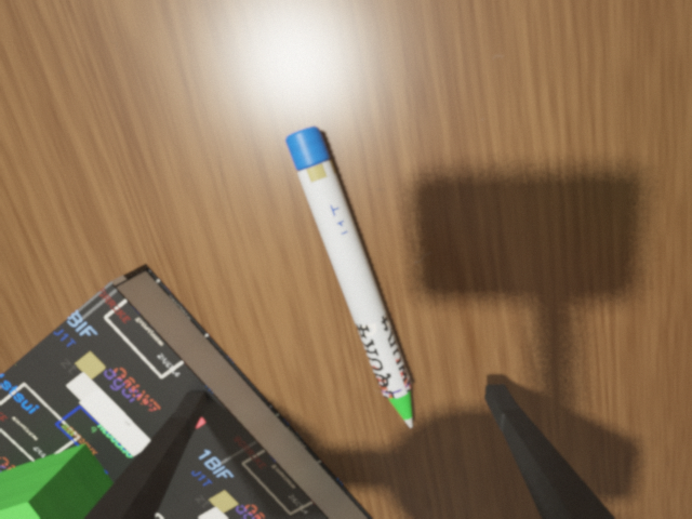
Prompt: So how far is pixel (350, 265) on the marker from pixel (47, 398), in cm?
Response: Roughly 13.6 centimeters

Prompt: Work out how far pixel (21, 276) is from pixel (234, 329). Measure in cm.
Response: Roughly 9.6 centimeters

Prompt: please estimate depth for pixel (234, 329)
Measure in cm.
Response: Roughly 17.2 centimeters

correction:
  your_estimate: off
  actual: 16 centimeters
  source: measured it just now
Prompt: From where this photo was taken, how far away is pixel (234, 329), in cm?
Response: 16 centimeters

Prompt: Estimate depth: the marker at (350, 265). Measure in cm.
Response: Roughly 13.5 centimeters

